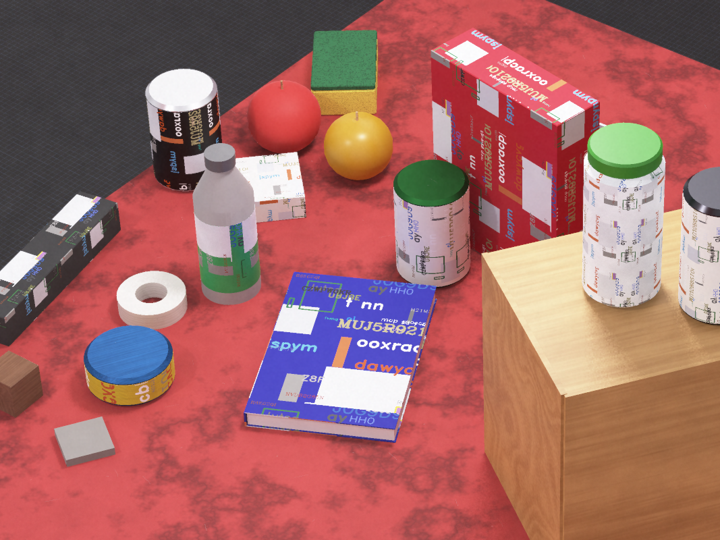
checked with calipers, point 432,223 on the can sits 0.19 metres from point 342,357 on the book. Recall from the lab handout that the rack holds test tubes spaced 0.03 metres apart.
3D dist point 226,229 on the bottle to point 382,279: 0.21 metres.
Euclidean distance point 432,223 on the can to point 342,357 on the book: 0.19 metres.
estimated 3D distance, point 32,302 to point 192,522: 0.4 metres.
